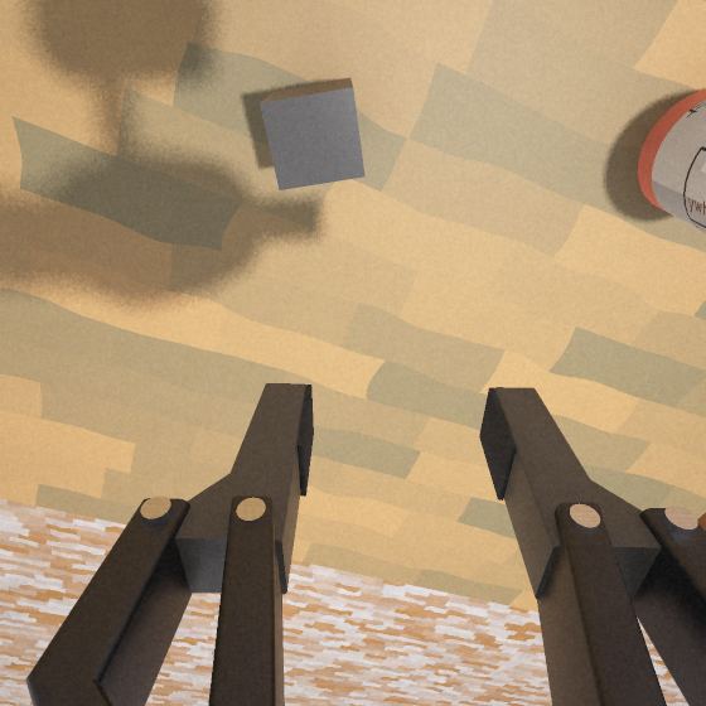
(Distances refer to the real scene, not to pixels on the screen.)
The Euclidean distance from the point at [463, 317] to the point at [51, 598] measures 201 cm.
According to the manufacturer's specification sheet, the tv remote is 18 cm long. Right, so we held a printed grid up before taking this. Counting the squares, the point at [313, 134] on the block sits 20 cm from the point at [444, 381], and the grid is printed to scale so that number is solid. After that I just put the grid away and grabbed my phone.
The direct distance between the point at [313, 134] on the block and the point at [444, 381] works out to 20 cm.
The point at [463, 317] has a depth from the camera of 32 cm.
